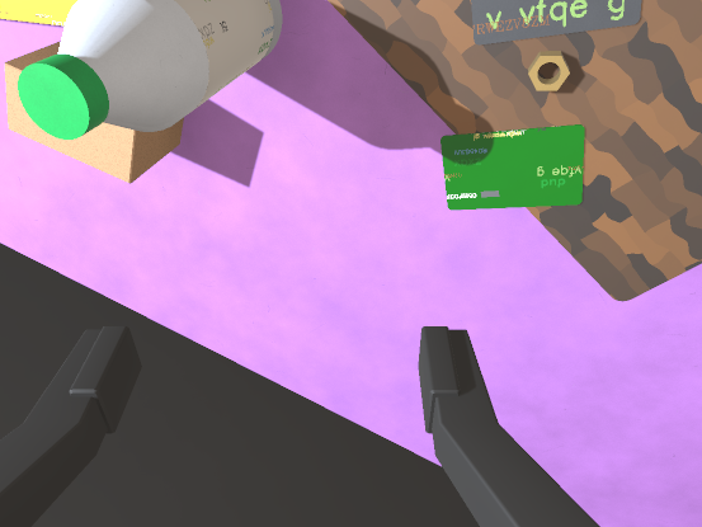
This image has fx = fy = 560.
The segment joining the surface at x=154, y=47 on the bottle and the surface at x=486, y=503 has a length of 22 centimeters.
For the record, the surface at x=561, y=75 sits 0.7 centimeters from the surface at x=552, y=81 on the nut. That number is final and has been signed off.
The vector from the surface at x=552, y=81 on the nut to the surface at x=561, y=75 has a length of 0.7 centimeters.
